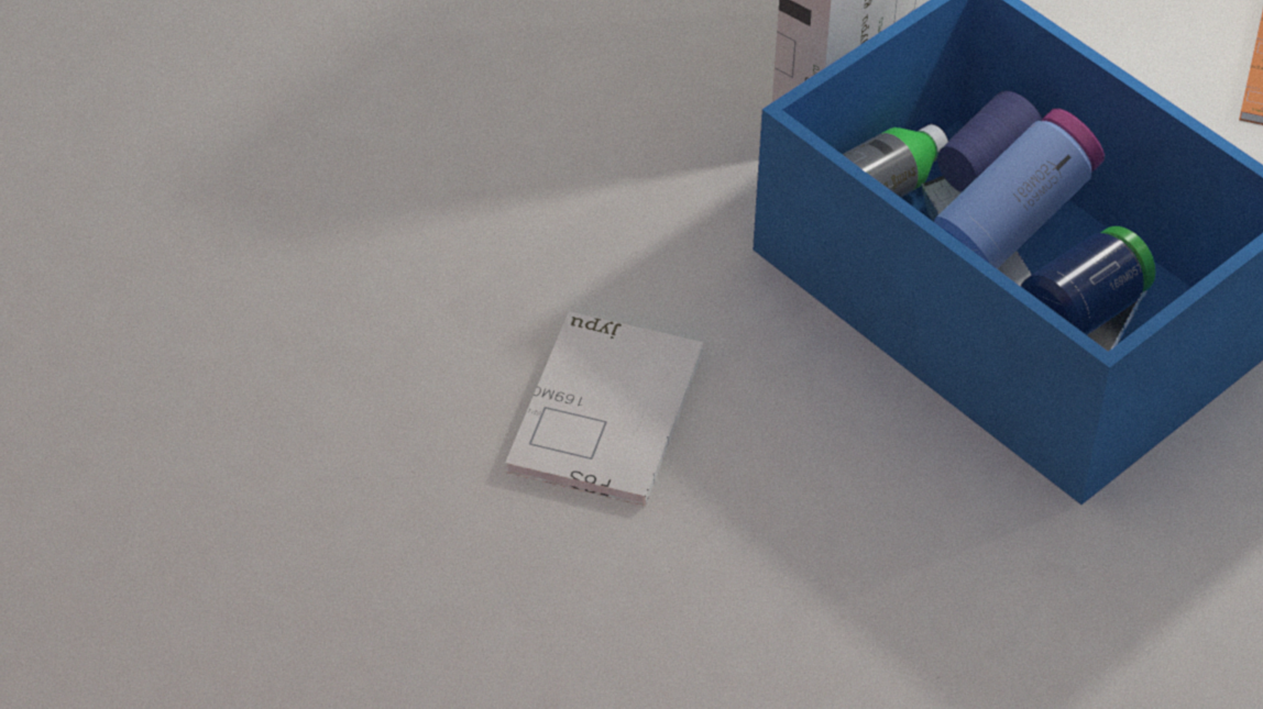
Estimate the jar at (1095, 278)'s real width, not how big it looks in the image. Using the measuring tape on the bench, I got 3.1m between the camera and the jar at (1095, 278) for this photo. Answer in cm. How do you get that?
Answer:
Distance from the camera ≈ 310.0 cm (as stated)
Opposite edges: (1071, 248), (1116, 314)
Span in pixels = √((1116 - 1071)² + (314 - 248)²) = 80 px
Focal length ≈ 3000 px
True span = distance from the camera × span in pixels / focal length = 310.0 × 80 / 3000 = 8.3 cm
